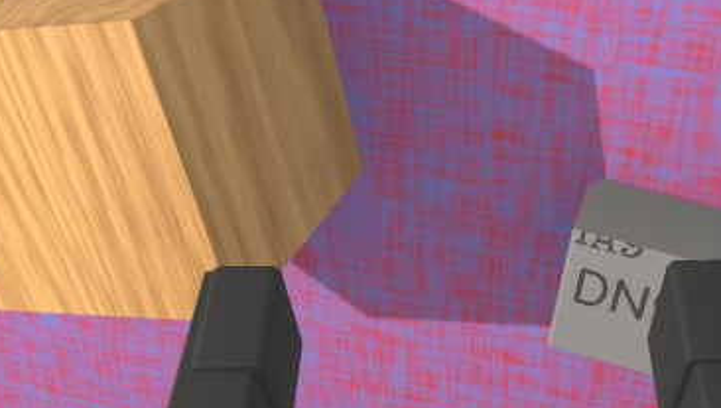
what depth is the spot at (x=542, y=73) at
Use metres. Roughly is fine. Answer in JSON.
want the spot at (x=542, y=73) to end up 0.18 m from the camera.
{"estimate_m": 0.17}
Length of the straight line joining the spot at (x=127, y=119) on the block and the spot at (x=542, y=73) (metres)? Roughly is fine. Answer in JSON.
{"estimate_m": 0.08}
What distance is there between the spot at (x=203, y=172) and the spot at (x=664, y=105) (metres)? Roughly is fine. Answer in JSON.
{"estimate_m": 0.09}
